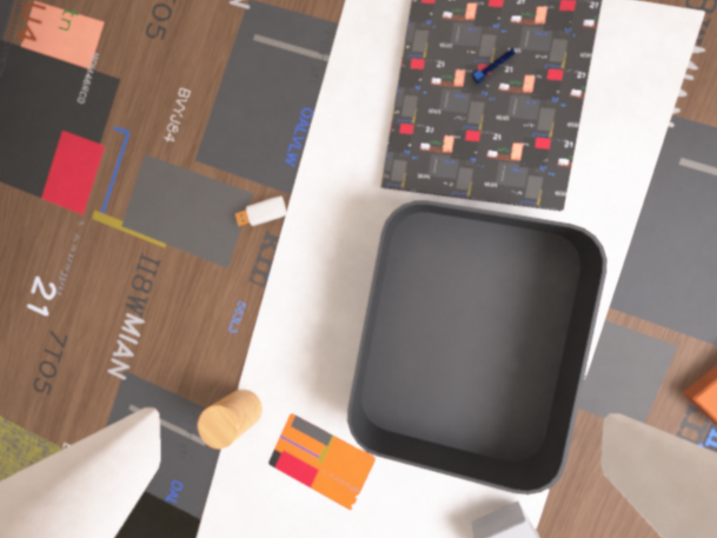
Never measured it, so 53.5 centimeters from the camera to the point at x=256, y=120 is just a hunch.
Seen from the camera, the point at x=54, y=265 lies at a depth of 48.6 centimeters.
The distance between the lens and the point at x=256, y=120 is 45.4 centimeters.
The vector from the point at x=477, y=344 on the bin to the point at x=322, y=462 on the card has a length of 17.1 centimeters.
